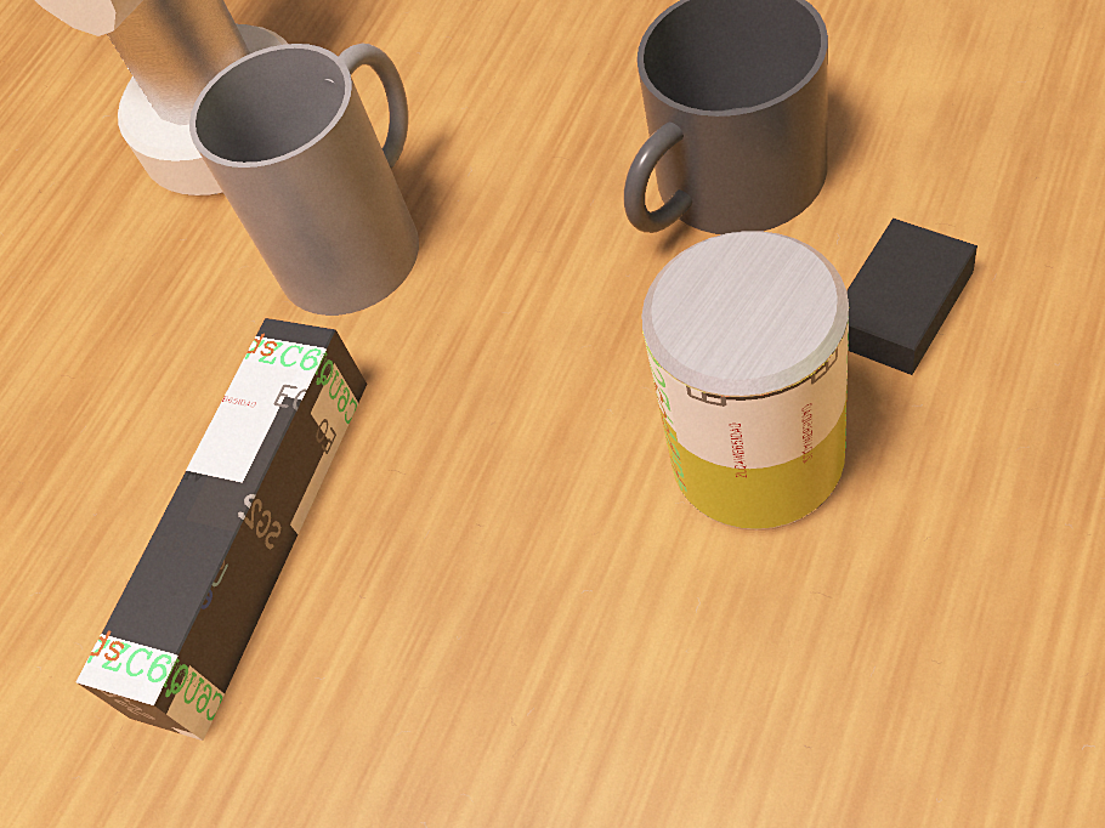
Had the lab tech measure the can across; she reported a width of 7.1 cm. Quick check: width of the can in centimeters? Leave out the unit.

7.1

